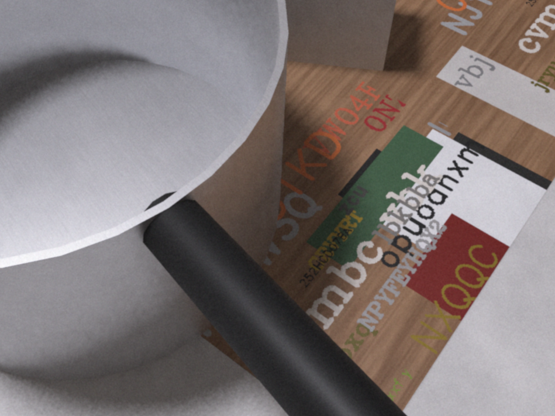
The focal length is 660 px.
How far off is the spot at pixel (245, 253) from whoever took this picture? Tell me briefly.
The depth of the spot at pixel (245, 253) is 19.5 centimetres.
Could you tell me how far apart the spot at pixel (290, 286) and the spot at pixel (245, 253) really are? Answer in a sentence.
The distance from the spot at pixel (290, 286) to the spot at pixel (245, 253) is 12.3 centimetres.
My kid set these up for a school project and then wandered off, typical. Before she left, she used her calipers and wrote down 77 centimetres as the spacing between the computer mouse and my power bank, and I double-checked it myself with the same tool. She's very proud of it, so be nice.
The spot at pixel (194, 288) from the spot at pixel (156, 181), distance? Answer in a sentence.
A straight line from the spot at pixel (194, 288) to the spot at pixel (156, 181) would be 16.2 centimetres long.
